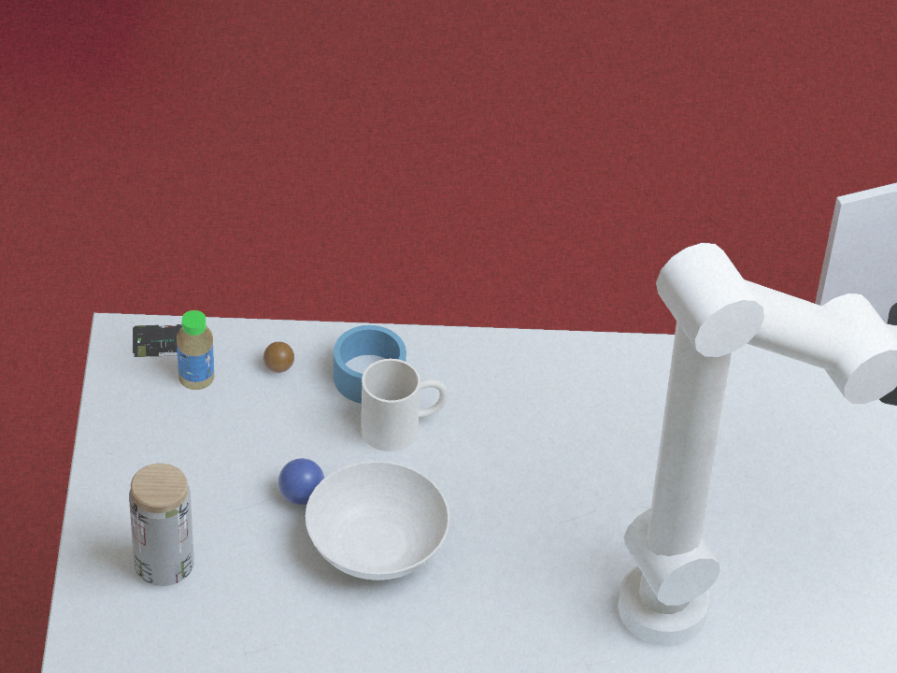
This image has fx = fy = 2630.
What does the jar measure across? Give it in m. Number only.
0.07
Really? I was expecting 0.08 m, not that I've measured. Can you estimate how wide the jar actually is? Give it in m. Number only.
0.07
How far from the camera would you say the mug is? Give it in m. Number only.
3.2
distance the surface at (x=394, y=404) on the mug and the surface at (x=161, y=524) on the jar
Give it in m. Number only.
0.35
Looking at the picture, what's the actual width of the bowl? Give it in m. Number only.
0.17
